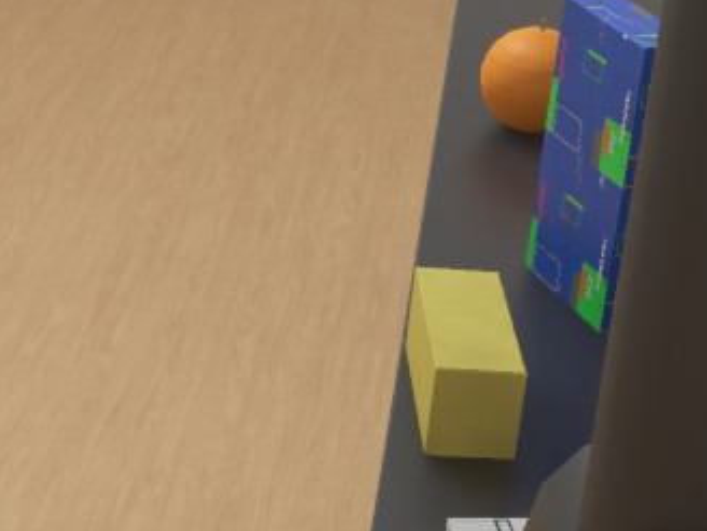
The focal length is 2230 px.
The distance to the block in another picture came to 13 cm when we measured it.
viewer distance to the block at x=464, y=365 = 114 cm
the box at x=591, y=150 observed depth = 131 cm
